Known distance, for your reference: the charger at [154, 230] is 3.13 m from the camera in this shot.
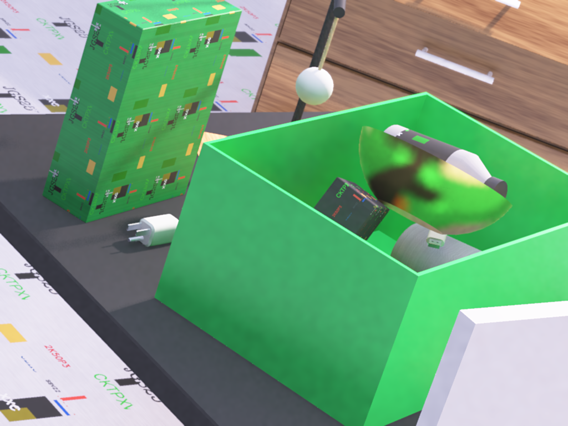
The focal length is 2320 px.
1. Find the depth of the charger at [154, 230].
Along the camera's viewing axis, the charger at [154, 230] is 3.13 m out.
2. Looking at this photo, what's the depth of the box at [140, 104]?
The depth at the box at [140, 104] is 3.12 m.
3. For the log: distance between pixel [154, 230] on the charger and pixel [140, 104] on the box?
As the crow flies, pixel [154, 230] on the charger to pixel [140, 104] on the box is 0.17 m.
